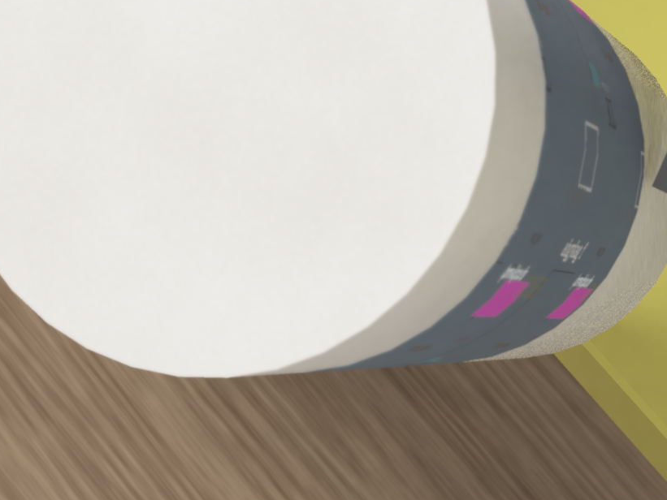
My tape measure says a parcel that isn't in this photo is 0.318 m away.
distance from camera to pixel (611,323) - 0.543 m.
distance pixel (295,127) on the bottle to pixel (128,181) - 0.027 m.
